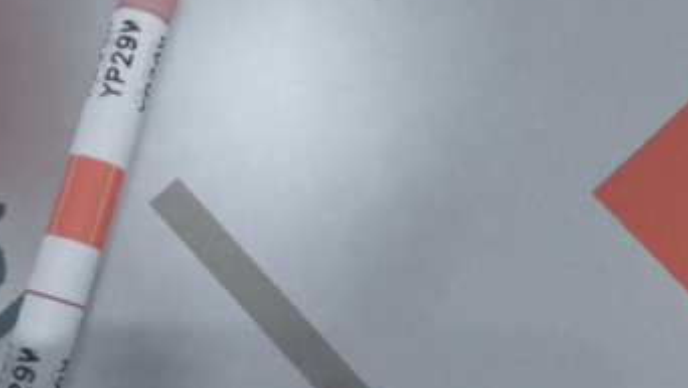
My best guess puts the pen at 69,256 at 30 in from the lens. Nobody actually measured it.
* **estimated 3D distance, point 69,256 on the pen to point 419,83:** 2.8 in
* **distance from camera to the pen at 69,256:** 5.1 in
